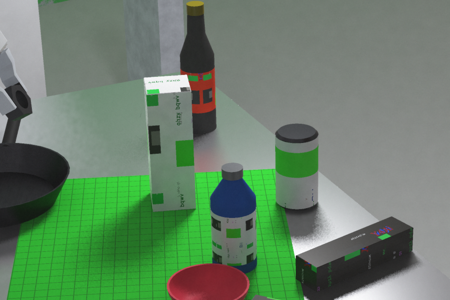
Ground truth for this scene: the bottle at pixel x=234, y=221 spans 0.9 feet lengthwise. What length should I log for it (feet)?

0.9 feet.

